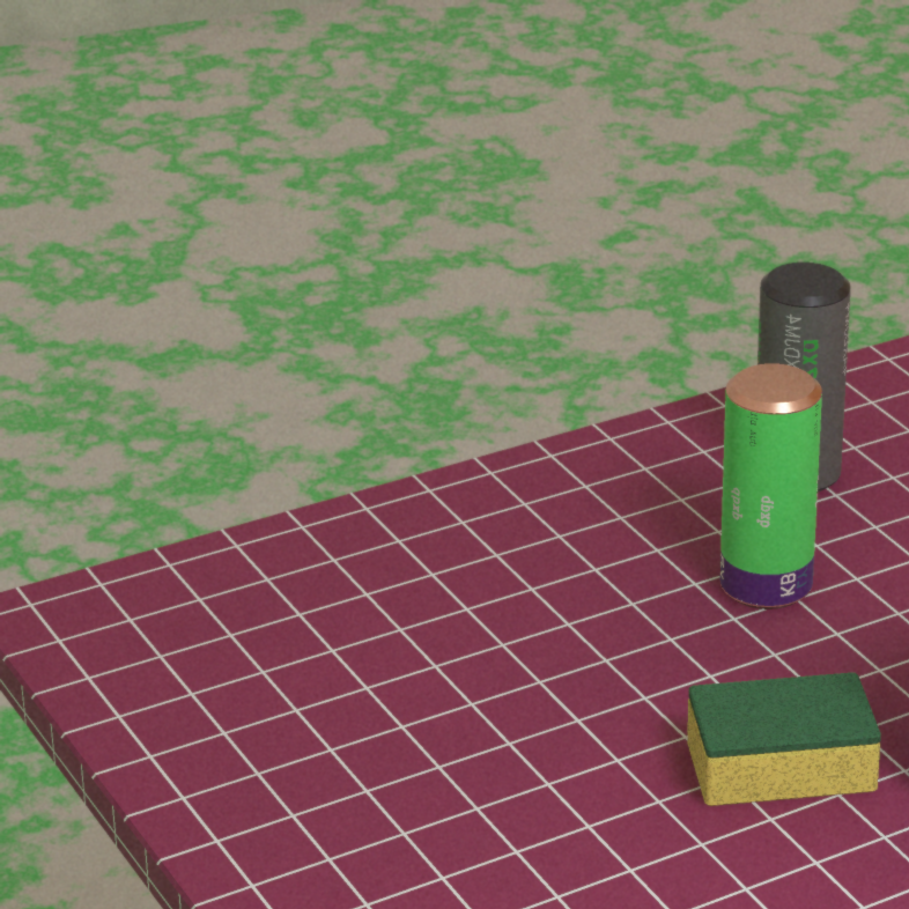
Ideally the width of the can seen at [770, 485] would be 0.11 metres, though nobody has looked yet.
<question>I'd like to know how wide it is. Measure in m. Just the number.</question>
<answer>0.05</answer>
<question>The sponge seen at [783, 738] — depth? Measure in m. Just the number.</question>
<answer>1.6</answer>
